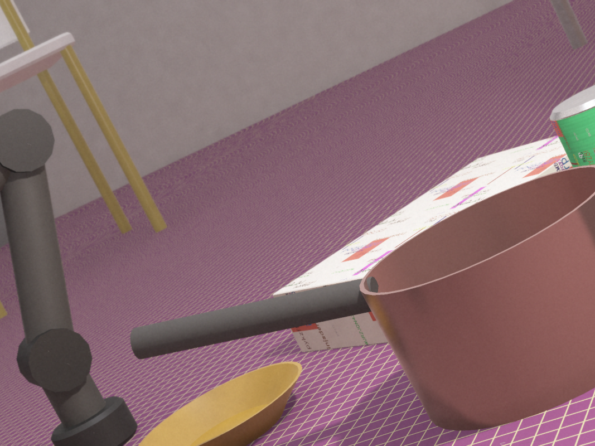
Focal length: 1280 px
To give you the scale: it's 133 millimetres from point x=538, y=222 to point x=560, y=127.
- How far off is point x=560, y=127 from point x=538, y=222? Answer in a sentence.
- No need to estimate: it's 133 millimetres.
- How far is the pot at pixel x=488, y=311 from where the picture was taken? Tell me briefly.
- Depth: 717 millimetres.
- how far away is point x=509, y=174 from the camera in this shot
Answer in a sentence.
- The camera is 1113 millimetres from point x=509, y=174.
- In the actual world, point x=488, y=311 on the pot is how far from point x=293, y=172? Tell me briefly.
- Straight line: 1843 millimetres.
